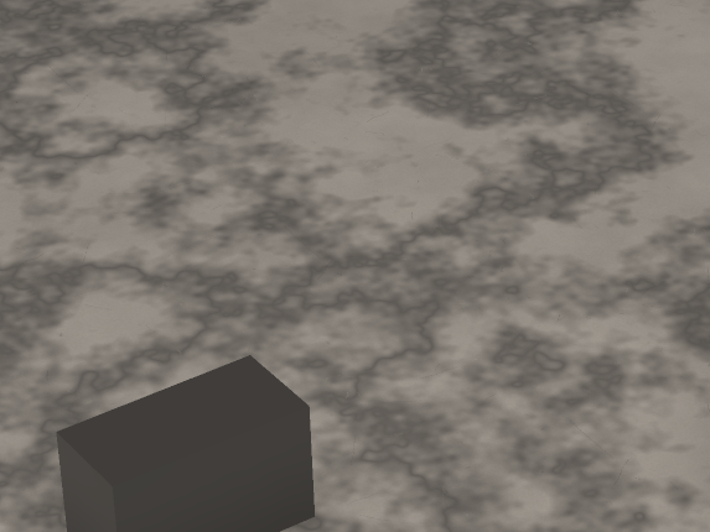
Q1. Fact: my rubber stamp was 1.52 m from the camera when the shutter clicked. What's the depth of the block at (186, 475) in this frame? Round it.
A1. Approx. 1.05 m.

